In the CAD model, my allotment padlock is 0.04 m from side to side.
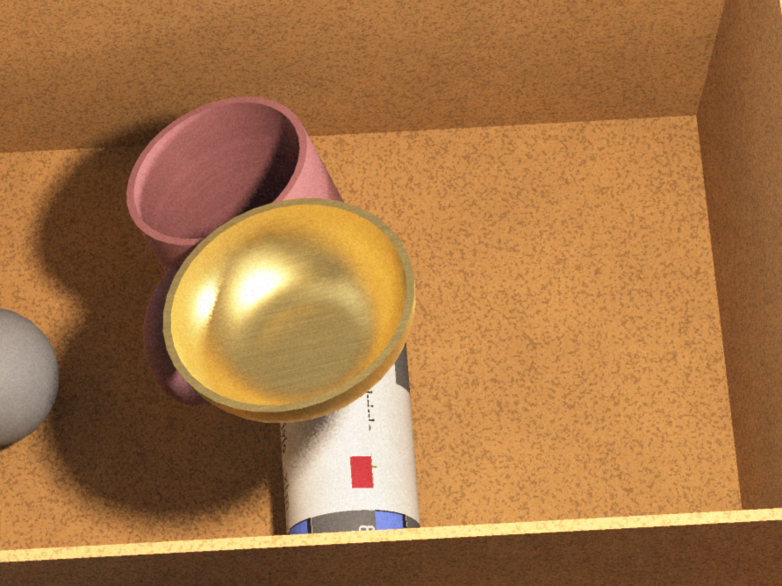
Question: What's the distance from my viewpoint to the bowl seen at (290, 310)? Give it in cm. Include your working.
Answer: Physical size ≈ 9.4 cm
Opposite edges: (163, 310), (413, 310)
Apparent size = 413 - 163 = 250 px
Focal length ≈ 3360 px
Depth = focal length · physical size / apparent size = 3360 · 9.4 / 250 = 126.3 cm
